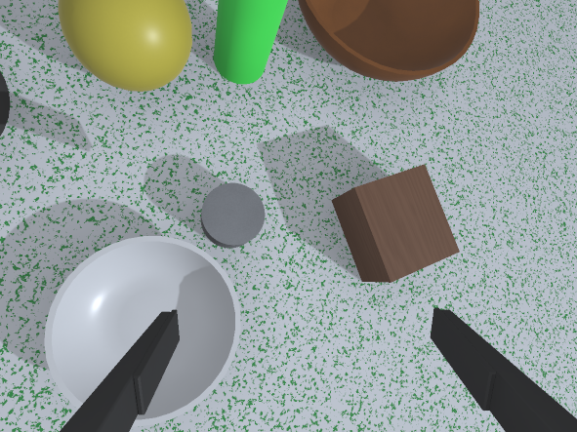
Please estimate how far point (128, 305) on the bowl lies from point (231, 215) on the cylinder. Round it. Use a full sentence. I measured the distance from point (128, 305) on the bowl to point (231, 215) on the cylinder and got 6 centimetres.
Between point (128, 305) on the bowl and point (231, 215) on the cylinder, the distance is 6 centimetres.
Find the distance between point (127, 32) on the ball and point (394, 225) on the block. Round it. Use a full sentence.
From point (127, 32) on the ball to point (394, 225) on the block it is 14 centimetres.
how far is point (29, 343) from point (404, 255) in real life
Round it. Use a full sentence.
The direct distance between point (404, 255) and point (29, 343) works out to 17 centimetres.
